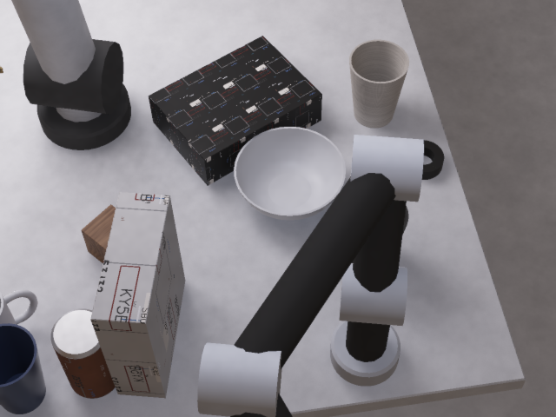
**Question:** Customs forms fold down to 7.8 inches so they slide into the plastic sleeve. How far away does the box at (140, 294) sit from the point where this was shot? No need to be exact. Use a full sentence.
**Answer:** The distance from the camera to the box at (140, 294) is 41 inches.

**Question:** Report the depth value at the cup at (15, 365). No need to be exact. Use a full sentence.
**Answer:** Relative to the camera, the cup at (15, 365) sits at a depth of 47 inches.

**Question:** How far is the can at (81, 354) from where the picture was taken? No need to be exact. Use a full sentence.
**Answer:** Seen from the camera, the can at (81, 354) lies at a depth of 43 inches.

